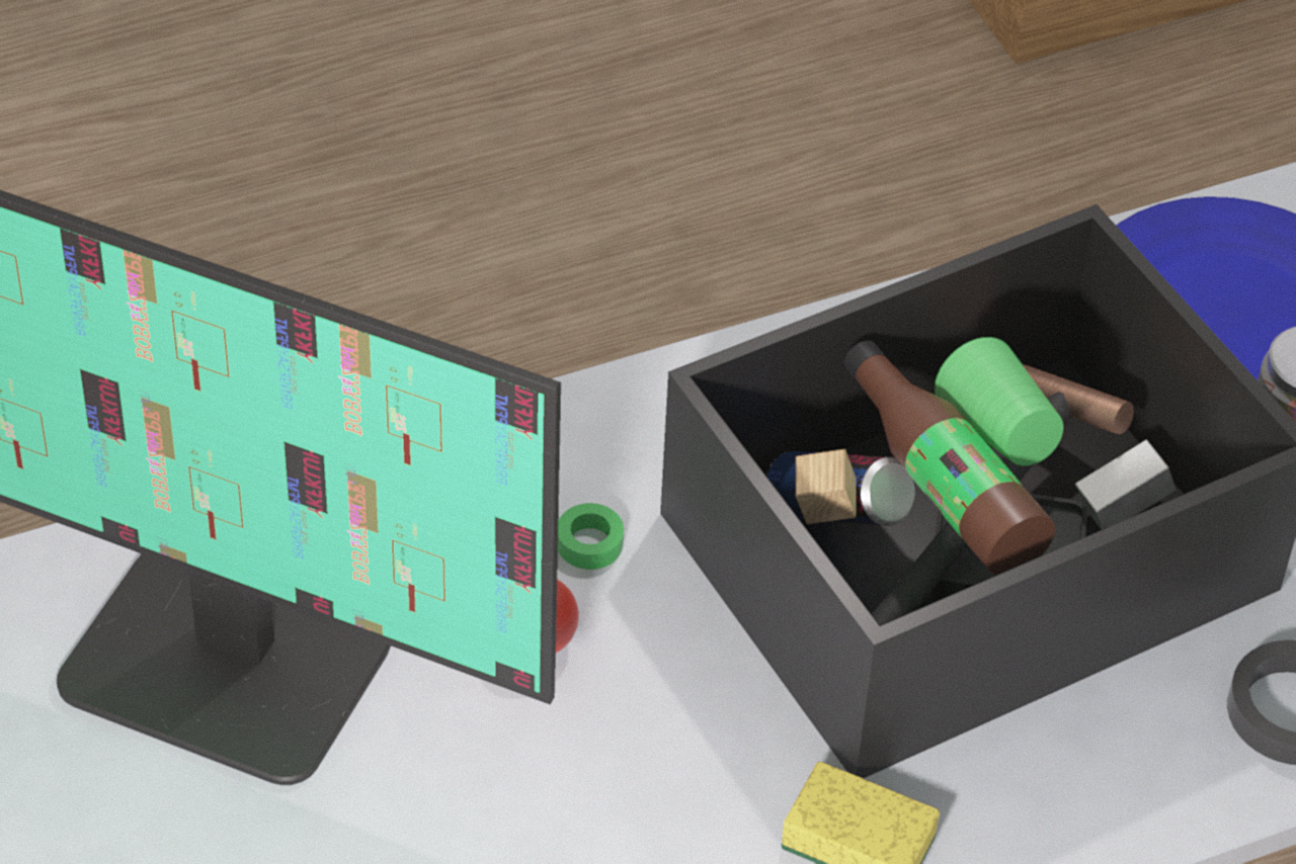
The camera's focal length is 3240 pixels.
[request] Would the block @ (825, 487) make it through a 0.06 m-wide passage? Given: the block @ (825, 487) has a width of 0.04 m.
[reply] yes
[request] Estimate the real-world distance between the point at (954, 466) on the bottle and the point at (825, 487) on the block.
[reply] 0.09 m
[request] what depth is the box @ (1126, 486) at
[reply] 2.3 m
